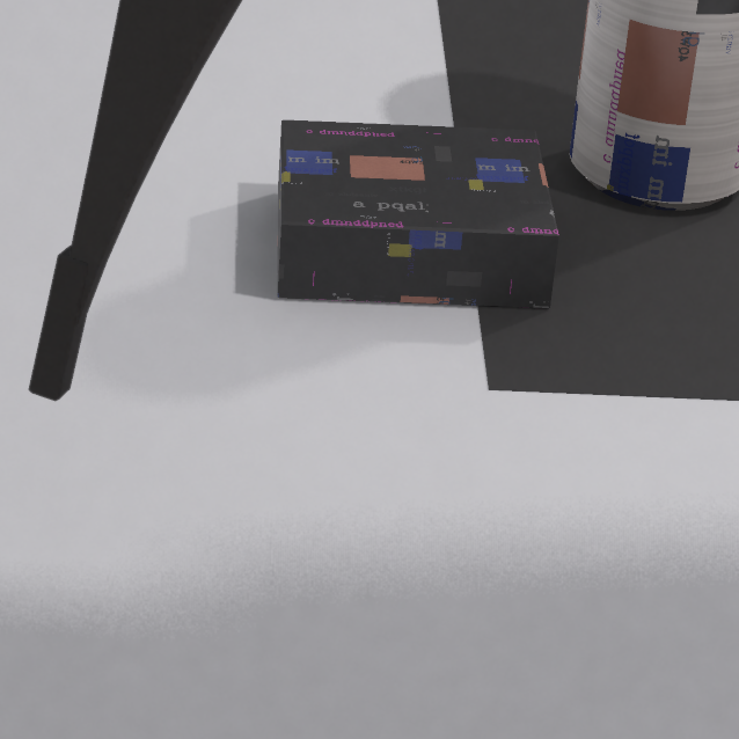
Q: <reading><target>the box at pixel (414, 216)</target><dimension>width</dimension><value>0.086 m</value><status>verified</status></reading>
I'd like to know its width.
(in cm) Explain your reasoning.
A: Physical size = 8.6 cm (given)
So the width is 8.6 cm.
